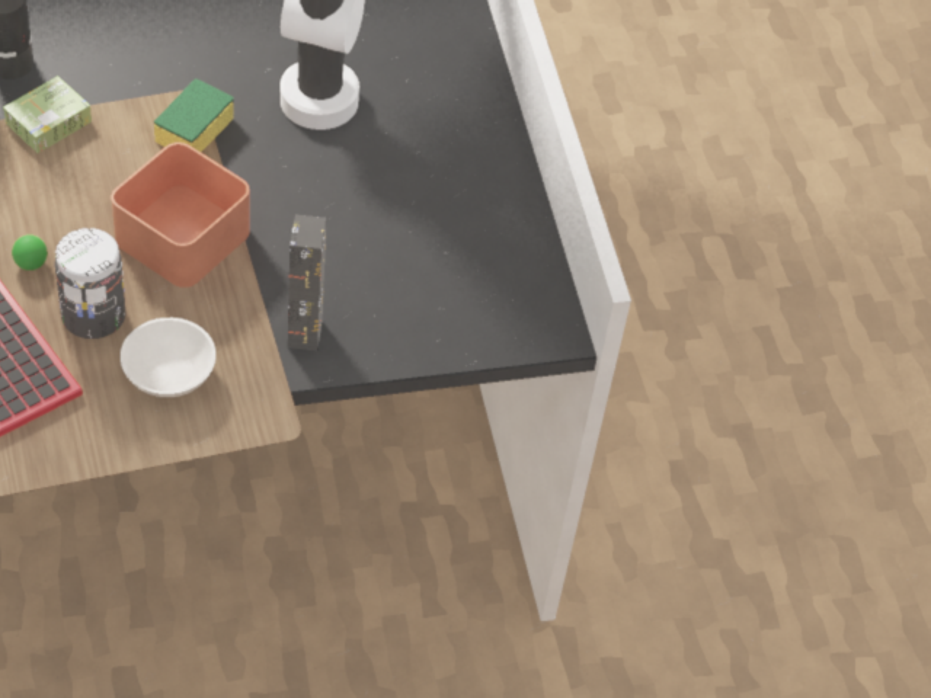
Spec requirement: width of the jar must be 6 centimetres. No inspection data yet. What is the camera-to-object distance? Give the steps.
Actual size ≈ 7.4 cm
Edge pixels: (57, 286), (122, 280)
Apparent size = √((122 − 57)² + (286 − 280)²) = 65 px
Focal length ≈ 2010 px
Depth = focal length × actual size / apparent size = 2010 × 7.4 / 65 = 228.8 cm
